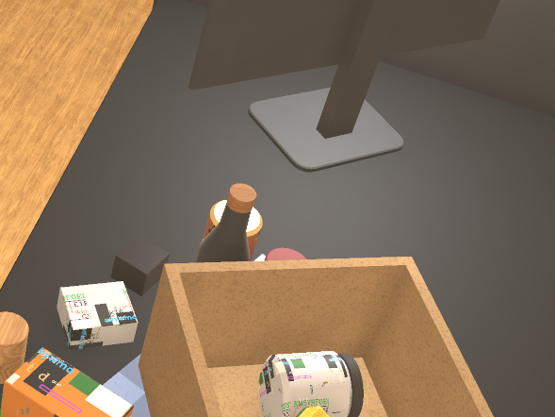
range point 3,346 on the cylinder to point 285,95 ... 0.753 m
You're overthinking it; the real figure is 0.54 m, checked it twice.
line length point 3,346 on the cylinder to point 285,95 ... 0.54 m
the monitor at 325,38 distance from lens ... 1.09 m
